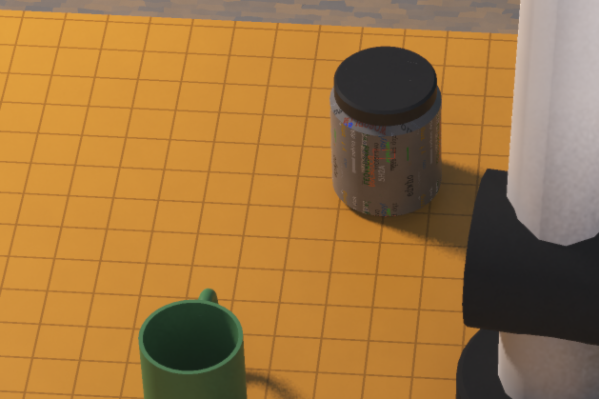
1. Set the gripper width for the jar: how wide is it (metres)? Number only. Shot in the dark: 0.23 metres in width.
0.08
